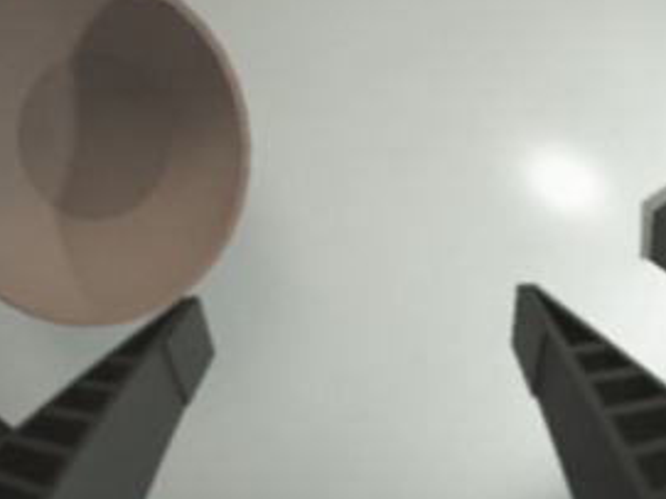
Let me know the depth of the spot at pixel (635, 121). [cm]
Roughly 23.5 cm

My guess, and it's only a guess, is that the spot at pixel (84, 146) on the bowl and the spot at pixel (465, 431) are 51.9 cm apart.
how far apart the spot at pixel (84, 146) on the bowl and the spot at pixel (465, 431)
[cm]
Roughly 33.7 cm

